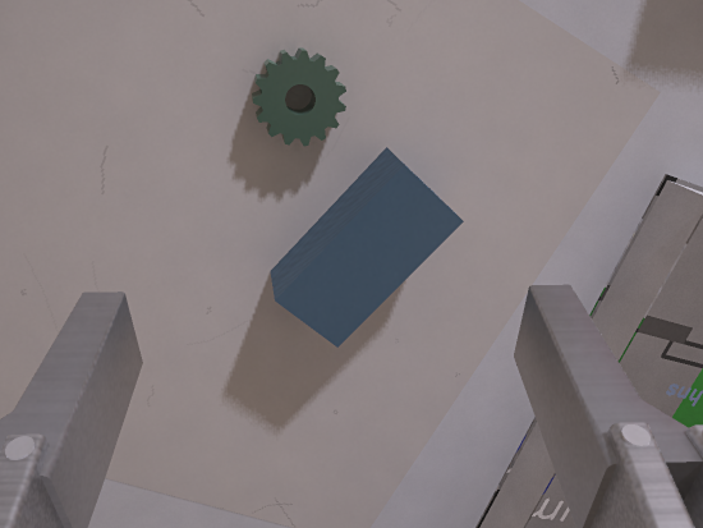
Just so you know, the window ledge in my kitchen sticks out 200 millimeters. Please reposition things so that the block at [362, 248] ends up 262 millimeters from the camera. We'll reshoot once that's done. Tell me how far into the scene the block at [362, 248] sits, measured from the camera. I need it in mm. 214 millimeters
